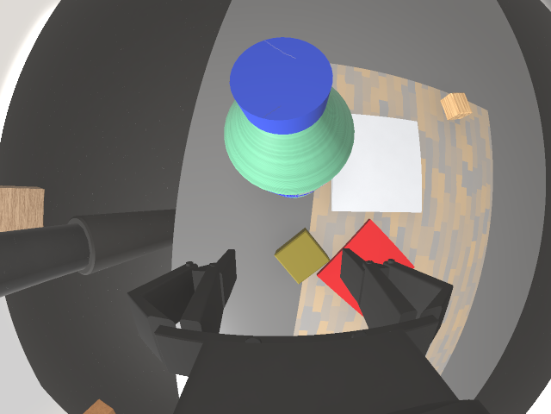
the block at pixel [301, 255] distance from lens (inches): 8
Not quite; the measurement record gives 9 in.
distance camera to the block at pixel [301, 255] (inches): 9
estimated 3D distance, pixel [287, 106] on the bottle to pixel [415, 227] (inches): 10
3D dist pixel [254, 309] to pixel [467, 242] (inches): 13
